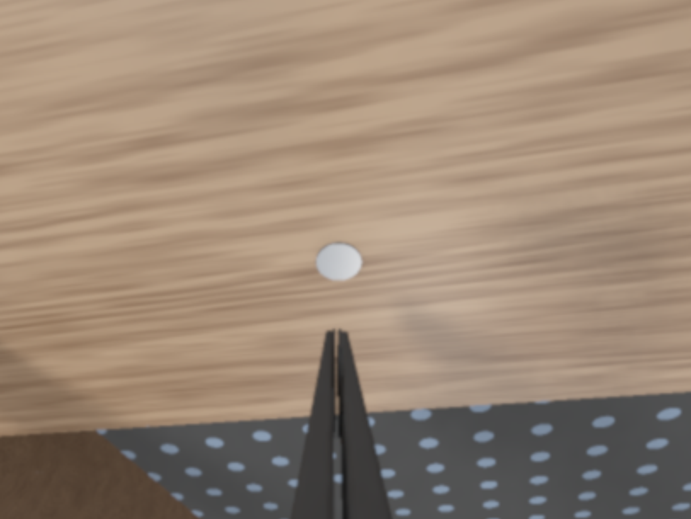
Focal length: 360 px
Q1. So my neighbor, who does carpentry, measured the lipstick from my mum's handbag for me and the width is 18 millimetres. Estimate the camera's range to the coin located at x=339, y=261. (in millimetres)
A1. Around 180 millimetres.

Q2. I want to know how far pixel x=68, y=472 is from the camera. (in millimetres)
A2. Maybe 527 millimetres.

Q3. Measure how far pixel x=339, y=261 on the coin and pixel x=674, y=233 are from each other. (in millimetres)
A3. Looks like 156 millimetres.

